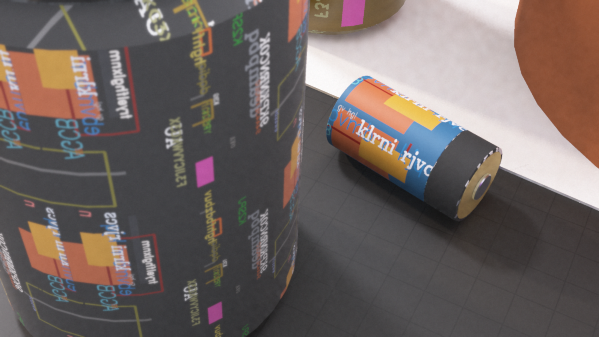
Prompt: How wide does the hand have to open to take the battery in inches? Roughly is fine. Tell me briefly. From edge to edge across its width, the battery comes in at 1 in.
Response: The battery measures 1 in across.

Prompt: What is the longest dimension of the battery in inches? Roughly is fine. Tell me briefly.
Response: The overall length of the battery works out to 2 in.

